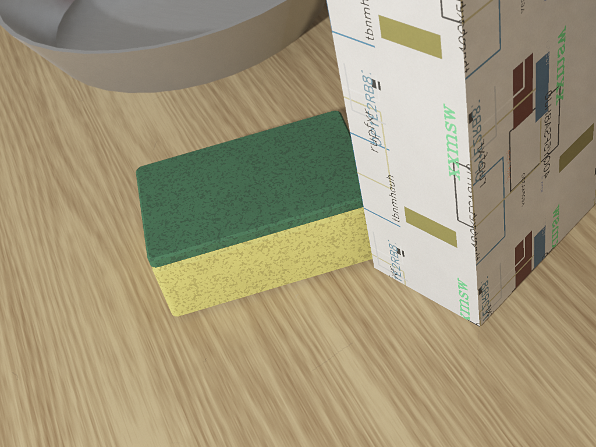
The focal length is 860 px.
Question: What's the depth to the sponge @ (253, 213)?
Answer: It's roughly 37.2 cm from the lens.

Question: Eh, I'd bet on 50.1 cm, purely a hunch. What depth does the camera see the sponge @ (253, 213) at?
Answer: Depth: 37.2 cm.

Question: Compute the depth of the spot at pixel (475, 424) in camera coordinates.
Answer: The camera is 32.4 cm from the spot at pixel (475, 424).

